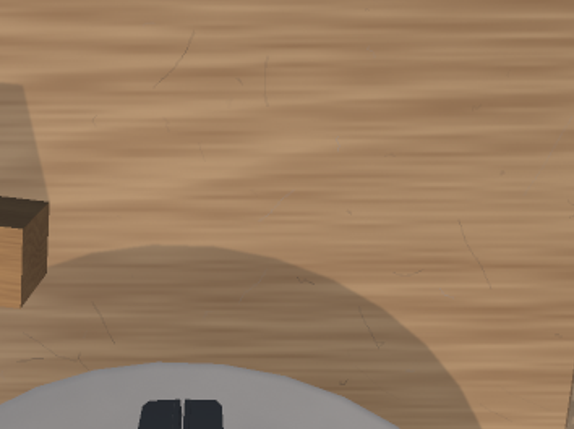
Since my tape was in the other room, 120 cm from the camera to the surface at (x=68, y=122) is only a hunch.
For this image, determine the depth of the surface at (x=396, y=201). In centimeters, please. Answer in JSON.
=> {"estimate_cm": 24.7}
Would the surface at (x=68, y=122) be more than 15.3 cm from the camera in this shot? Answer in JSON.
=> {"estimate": true}
